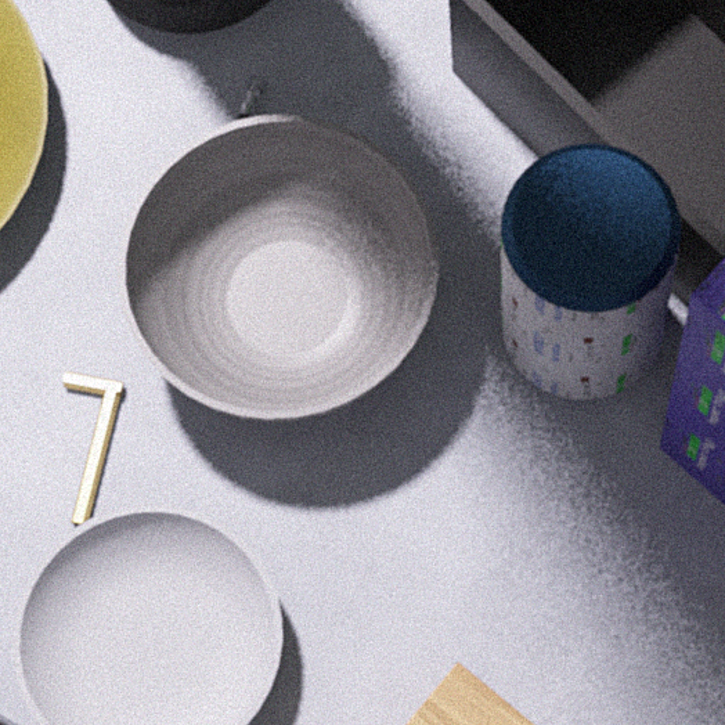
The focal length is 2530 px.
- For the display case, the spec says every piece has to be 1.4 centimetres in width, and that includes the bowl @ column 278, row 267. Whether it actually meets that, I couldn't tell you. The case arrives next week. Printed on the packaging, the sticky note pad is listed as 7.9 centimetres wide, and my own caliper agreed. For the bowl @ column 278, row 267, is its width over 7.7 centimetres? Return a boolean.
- True
